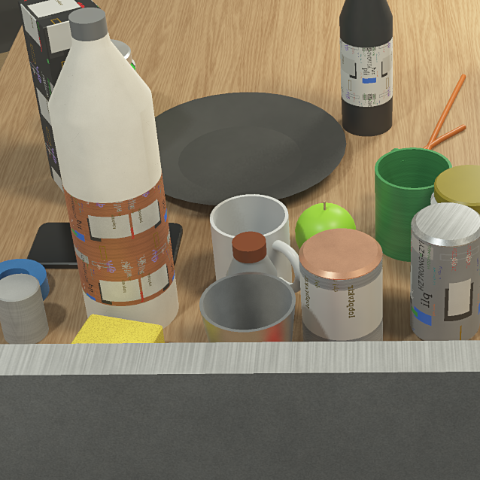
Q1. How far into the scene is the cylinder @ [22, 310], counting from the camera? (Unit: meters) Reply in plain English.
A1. Measured from the camera, the cylinder @ [22, 310] is 1.156 m away.

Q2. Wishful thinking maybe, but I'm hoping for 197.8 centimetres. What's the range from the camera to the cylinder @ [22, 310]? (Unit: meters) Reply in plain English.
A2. The cylinder @ [22, 310] is at a depth of 1.156 m.

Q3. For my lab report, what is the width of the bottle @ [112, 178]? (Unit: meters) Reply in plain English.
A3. The true width of the bottle @ [112, 178] is 0.085 m.

